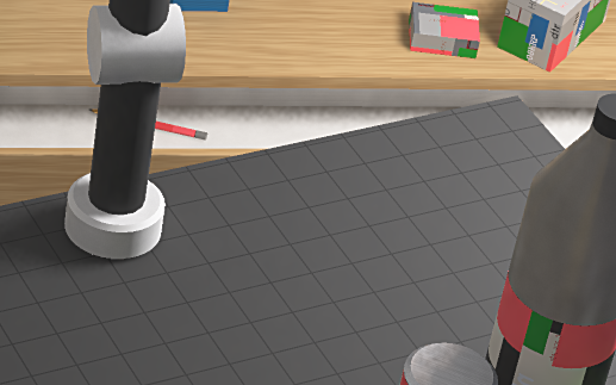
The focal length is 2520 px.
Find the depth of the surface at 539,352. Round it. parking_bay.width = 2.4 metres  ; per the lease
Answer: 1.8 metres
